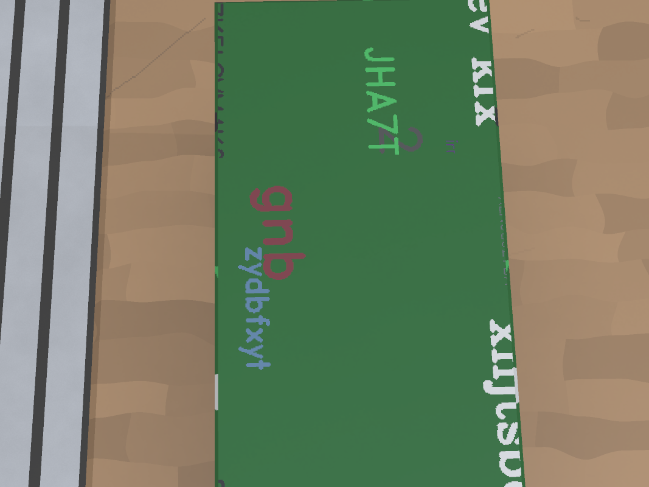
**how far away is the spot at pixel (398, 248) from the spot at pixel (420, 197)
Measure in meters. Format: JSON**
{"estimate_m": 0.013}

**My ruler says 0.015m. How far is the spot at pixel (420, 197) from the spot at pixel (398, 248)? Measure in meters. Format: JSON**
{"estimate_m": 0.015}

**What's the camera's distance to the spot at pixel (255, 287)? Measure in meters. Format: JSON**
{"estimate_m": 0.393}

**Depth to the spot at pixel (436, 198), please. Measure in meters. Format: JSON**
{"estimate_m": 0.402}

